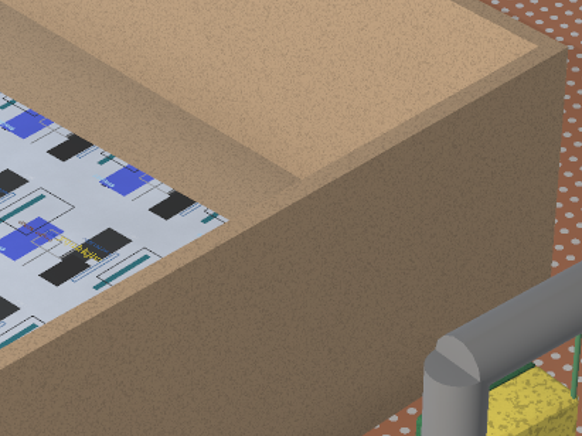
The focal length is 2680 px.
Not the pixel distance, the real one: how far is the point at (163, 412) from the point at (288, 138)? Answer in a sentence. In the real scene, the point at (163, 412) and the point at (288, 138) are separated by 13in, point to point.
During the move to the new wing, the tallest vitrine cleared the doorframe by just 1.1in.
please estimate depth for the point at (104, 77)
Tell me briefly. The point at (104, 77) sits 63.5in from the camera.
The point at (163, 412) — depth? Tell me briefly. The camera is separated from the point at (163, 412) by 48.2in.
